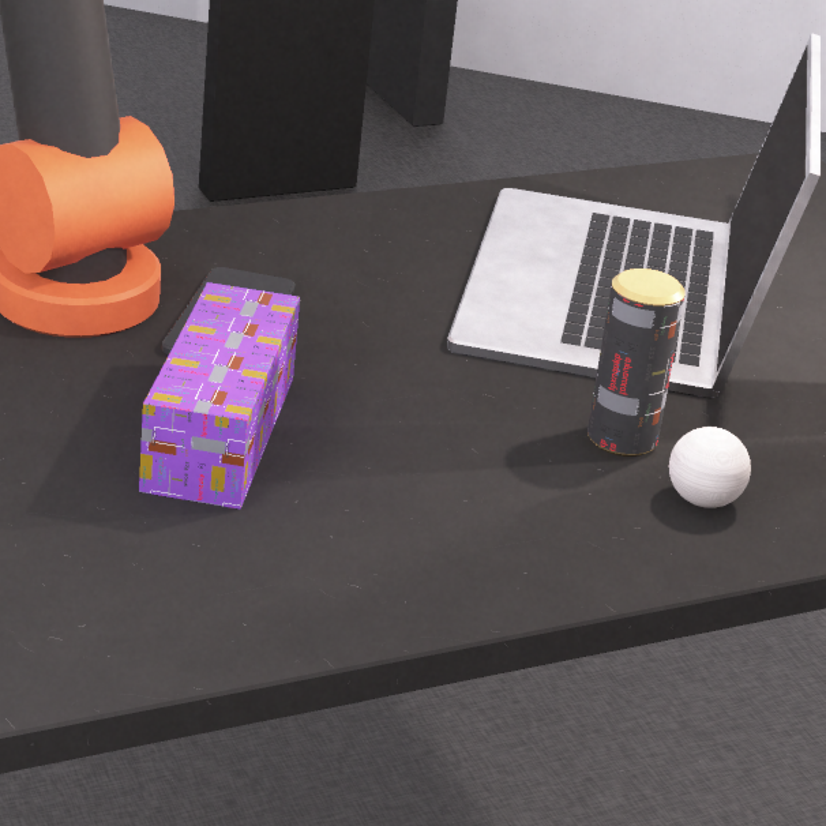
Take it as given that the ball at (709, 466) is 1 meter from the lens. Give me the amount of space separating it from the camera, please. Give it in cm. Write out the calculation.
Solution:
Distance from the camera = 100.0 cm, as given
No estimate is needed, so the answer is 100.0 cm.
